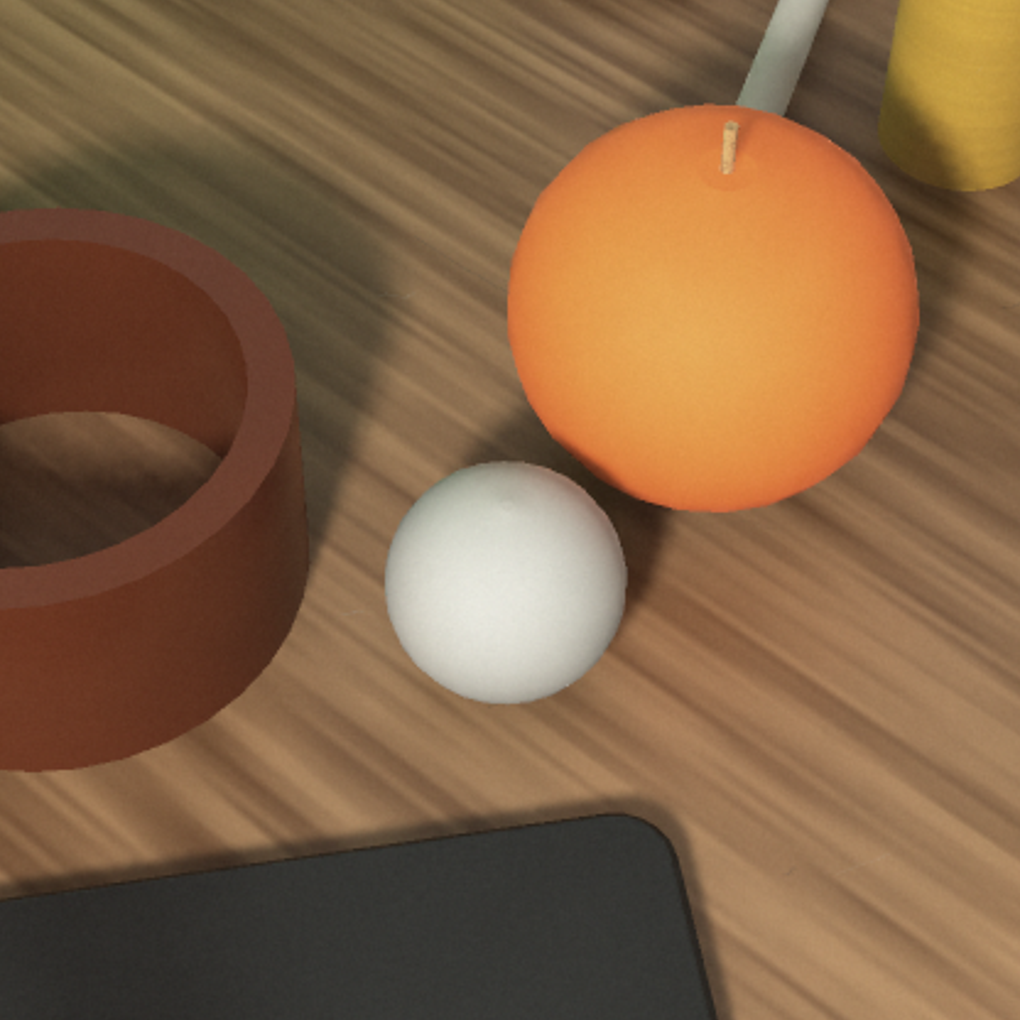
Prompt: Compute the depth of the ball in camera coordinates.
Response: 400 millimeters

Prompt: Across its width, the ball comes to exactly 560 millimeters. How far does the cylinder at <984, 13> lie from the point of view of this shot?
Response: 484 millimeters

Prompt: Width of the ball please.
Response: That 560 millimeters doesn't fit this picture. I'd estimate 41 millimeters.

